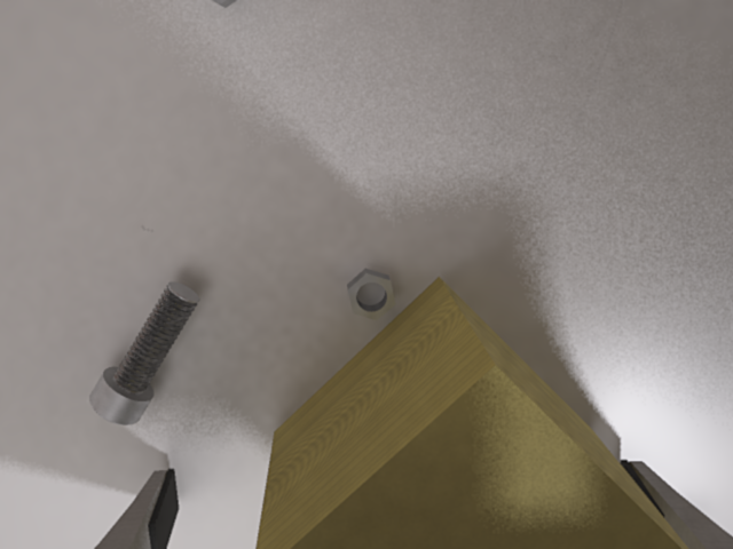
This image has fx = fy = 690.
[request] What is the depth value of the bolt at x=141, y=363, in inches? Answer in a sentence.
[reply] In camera coordinates, the bolt at x=141, y=363 has a depth of 5.8 inches.
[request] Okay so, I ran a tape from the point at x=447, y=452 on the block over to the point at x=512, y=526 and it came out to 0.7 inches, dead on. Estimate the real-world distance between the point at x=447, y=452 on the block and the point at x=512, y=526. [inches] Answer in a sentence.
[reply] From the point at x=447, y=452 on the block to the point at x=512, y=526 it is 0.7 inches.
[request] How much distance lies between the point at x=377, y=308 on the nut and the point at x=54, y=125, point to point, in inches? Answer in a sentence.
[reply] The vector from the point at x=377, y=308 on the nut to the point at x=54, y=125 has a length of 3.3 inches.
